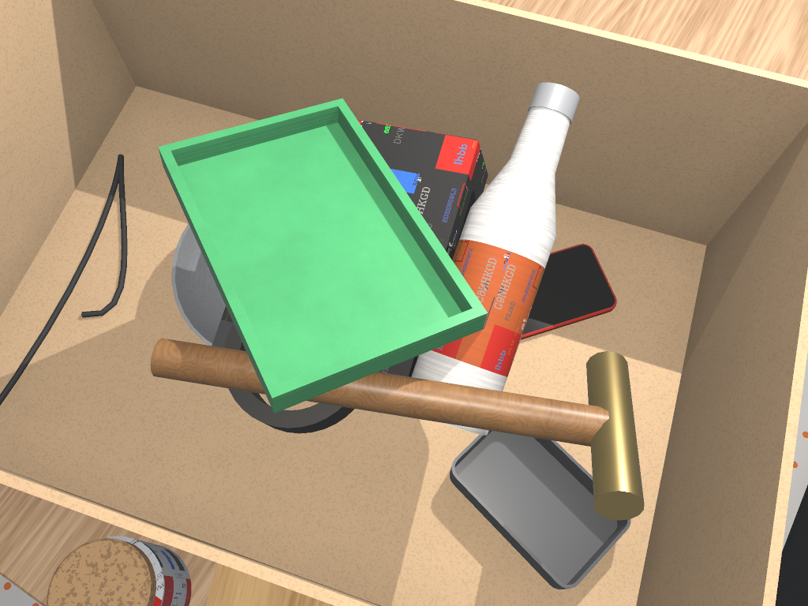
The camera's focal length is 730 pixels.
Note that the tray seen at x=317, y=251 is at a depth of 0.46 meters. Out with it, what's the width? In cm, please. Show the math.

Distance from the camera = 46.0 cm (your figure)
Edges: (216, 285), (409, 198)
Size in the image = √((409 − 216)² + (285 − 198)²) = 212 px
Real size = distance from the camera × size in the image ÷ focal length = 46.0 × 212 ÷ 730 = 13.4 cm
